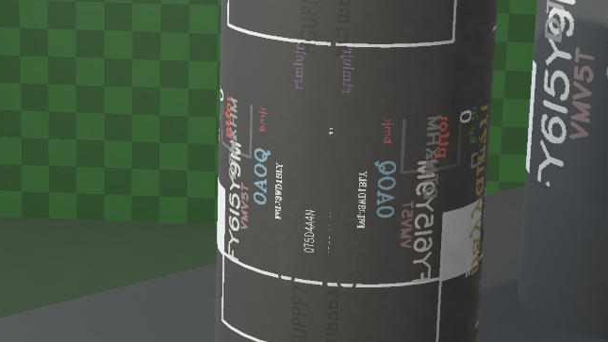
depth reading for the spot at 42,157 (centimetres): 369
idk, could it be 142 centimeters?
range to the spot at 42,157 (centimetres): 369
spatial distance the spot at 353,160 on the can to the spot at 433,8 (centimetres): 4
